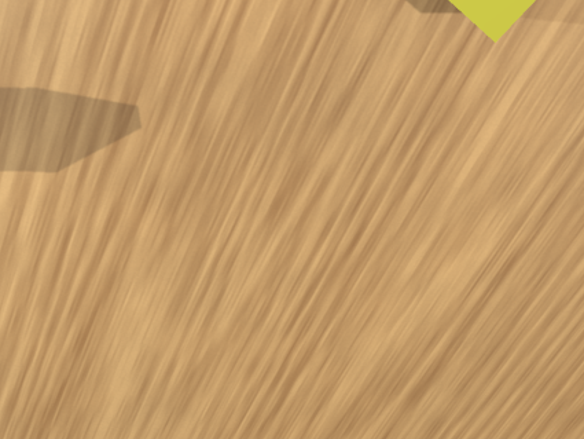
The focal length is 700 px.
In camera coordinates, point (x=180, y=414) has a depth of 30.5 cm.
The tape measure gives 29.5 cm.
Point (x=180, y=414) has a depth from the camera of 29.5 cm.
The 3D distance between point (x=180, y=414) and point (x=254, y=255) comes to 8.5 cm.
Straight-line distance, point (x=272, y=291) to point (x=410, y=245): 5.3 cm.
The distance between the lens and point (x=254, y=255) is 25.3 cm.
